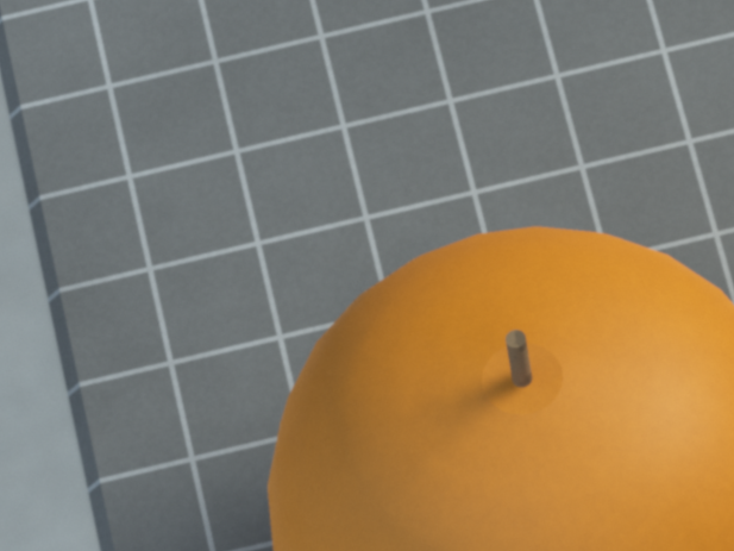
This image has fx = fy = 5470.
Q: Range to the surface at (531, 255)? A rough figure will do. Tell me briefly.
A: 27 inches or so.
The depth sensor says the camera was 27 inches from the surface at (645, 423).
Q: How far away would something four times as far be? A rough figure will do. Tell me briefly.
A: That comes to 108 inches.
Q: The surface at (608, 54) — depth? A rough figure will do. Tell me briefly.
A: That's 31 inches.
